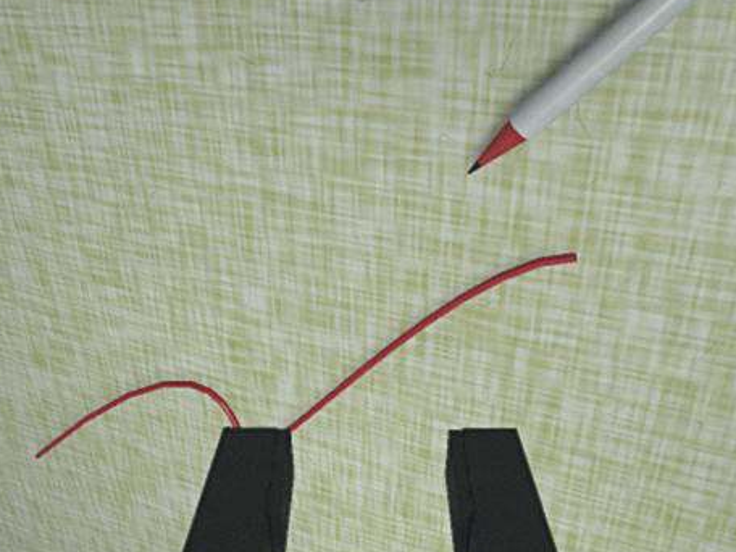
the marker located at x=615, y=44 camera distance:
28 centimeters
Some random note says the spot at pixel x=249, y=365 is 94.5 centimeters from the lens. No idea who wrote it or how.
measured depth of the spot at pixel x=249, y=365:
46.6 centimeters
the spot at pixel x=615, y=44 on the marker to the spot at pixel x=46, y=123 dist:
33 centimeters
